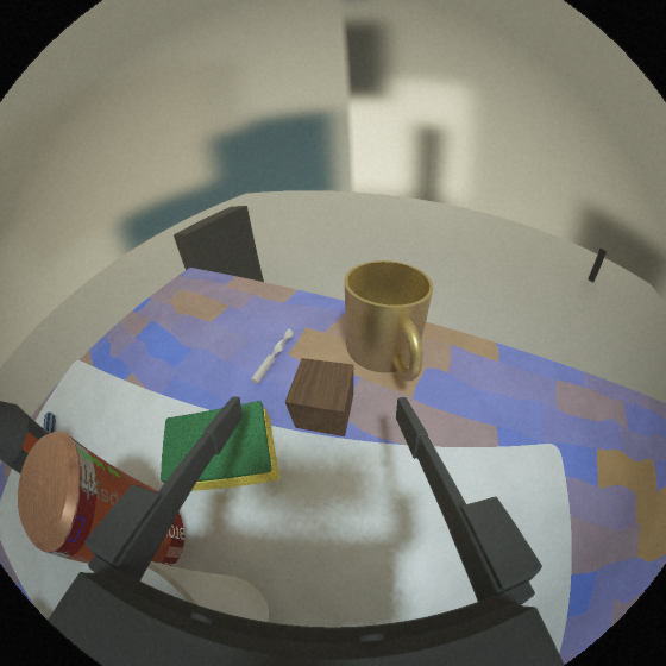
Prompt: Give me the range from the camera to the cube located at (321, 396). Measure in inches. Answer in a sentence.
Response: The camera is separated from the cube located at (321, 396) by 6.8 inches.

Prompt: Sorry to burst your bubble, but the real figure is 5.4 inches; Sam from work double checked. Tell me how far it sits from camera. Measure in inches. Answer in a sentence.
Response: The camera depth at the cube located at (321, 396) is 5.4 inches.

